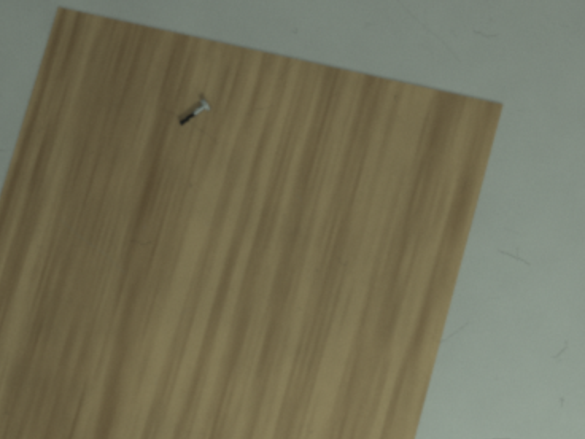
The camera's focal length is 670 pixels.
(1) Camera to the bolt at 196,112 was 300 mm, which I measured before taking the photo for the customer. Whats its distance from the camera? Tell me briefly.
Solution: 300 mm, going by the figure you gave.
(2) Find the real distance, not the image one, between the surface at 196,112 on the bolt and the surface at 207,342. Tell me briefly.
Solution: I get 104 mm.
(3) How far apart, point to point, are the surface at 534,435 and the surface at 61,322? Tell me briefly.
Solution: Straight line: 207 mm.
